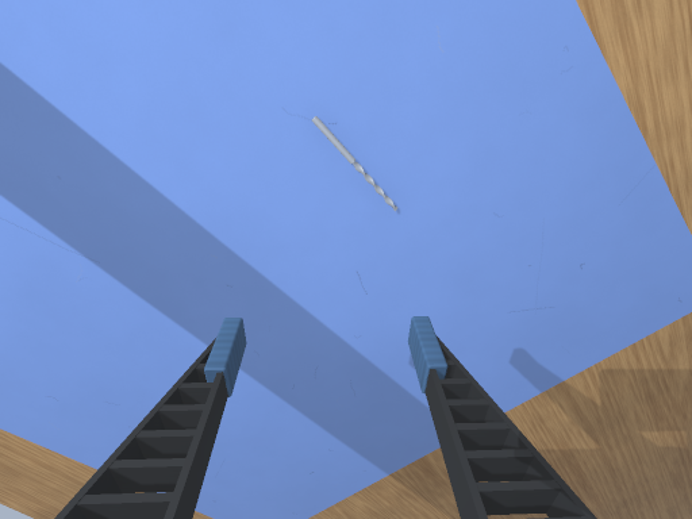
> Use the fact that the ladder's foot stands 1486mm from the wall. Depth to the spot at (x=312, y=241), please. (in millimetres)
185mm
